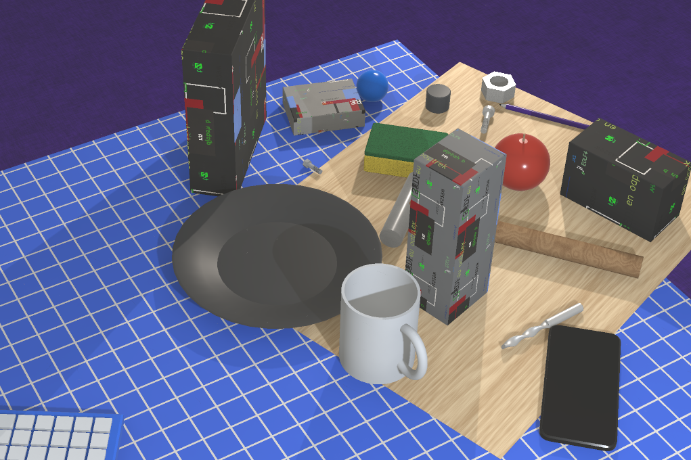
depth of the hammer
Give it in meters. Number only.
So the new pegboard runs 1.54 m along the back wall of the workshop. 1.44
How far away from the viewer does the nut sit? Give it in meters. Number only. 1.67
